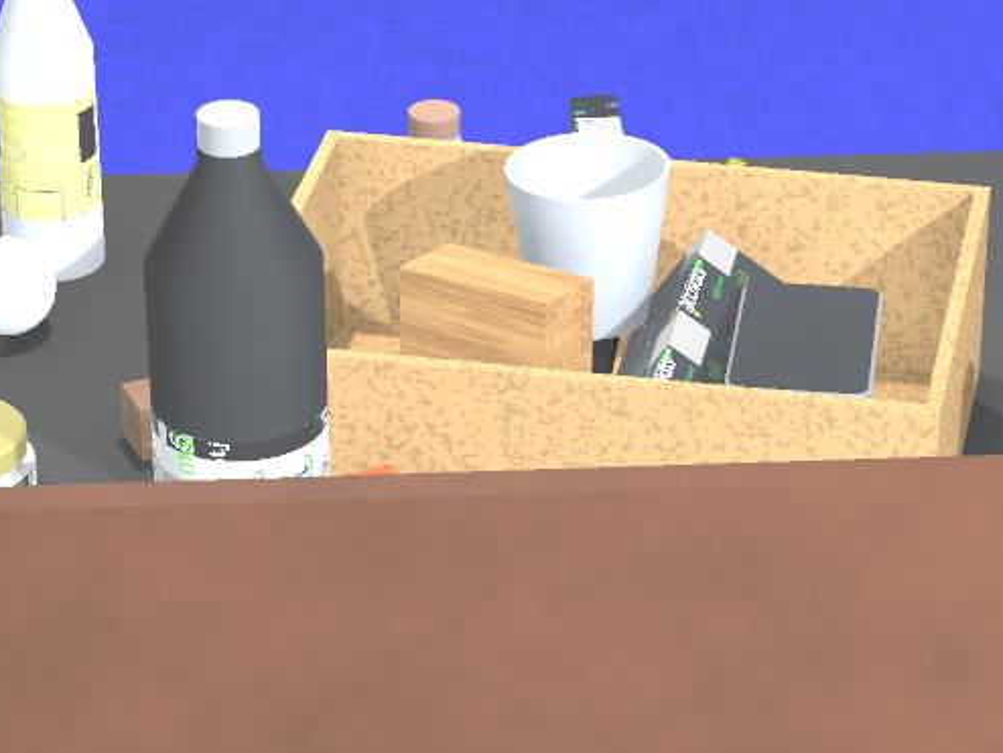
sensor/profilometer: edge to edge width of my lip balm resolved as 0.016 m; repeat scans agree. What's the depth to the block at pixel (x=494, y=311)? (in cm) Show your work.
True size ≈ 6.0 cm
Edge pixels: (492, 361), (502, 256)
Apparent size = √((502 - 492)² + (361 - 256)²) = 105 px
Focal length ≈ 4420 px
Distance = focal length · true size / apparent size = 4420 · 6.0 / 105 = 252.6 cm
